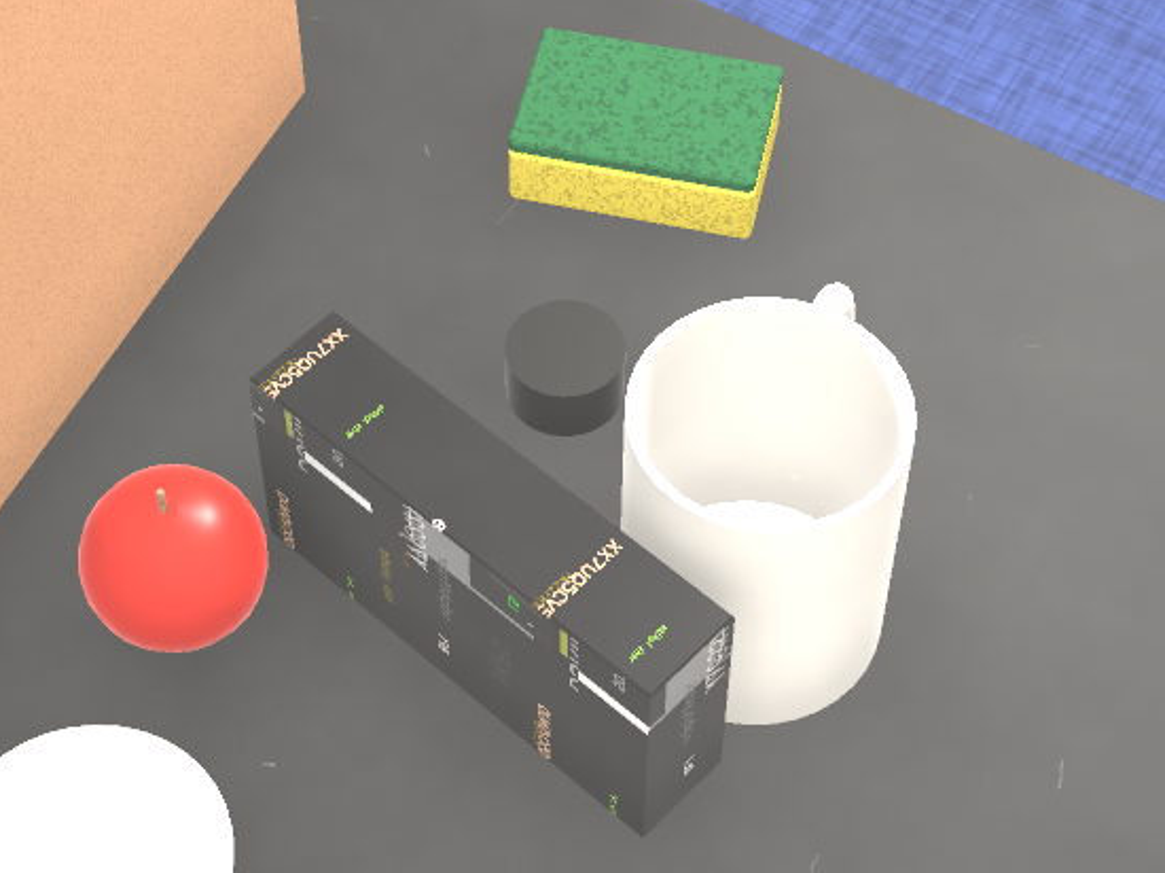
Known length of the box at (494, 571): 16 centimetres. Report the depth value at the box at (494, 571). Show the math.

Real size ≈ 16.0 cm, as given
Opposite edges: (257, 372), (722, 755)
Apparent size = √((722 - 257)² + (755 - 372)²) = 602 px
Focal length ≈ 2830 px
Distance = focal length · real size / apparent size = 2830 · 16.0 / 602 = 75.2 cm
